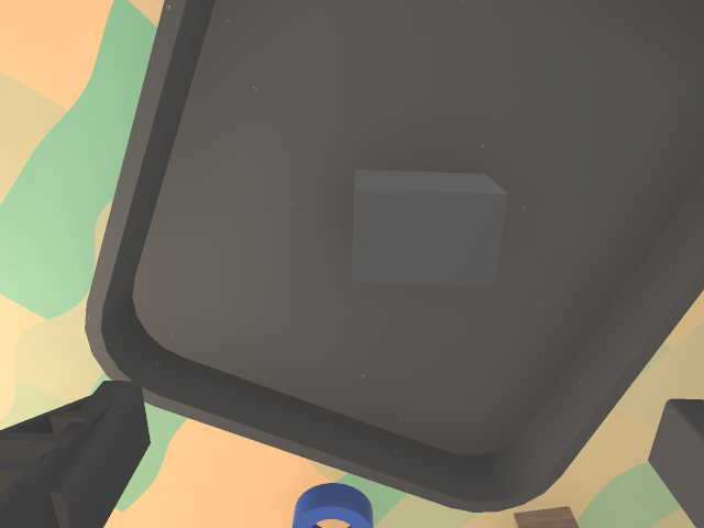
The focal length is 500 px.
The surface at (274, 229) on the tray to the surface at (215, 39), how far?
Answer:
0.094 metres
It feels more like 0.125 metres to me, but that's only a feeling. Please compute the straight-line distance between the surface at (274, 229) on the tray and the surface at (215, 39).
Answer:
0.094 metres
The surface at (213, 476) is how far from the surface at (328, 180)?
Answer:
0.213 metres
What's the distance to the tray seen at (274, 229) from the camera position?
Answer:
0.263 metres
